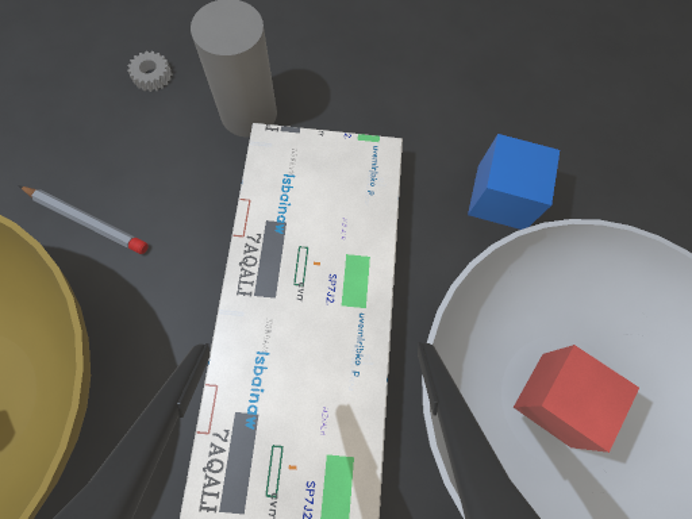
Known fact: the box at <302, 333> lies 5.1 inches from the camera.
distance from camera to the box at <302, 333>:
5.1 inches
